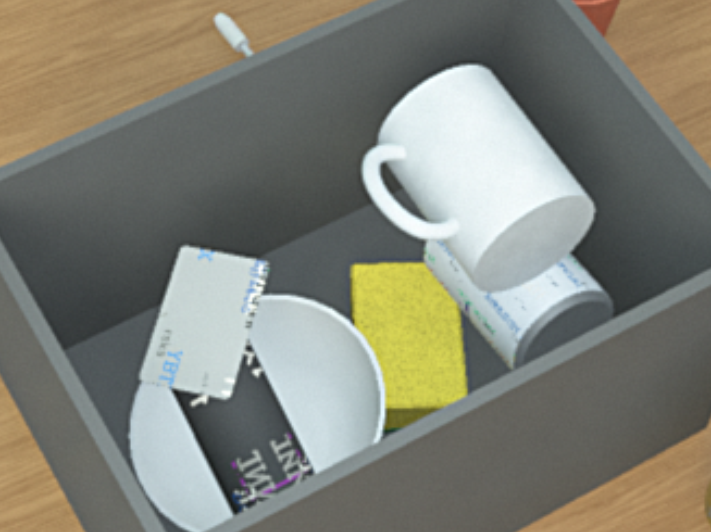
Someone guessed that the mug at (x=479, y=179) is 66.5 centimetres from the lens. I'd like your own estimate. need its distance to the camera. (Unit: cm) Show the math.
Real size: about 13.3 cm
Edges: (404, 100), (541, 274)
Size in pixels = sqrt((541 - 404)^2 + (274 - 100)^2) = 221 px
Focal length: about 2000 px
Distance from the camera = focal length * real size / size in pixels = 2000 * 13.3 / 221 = 120.4 cm
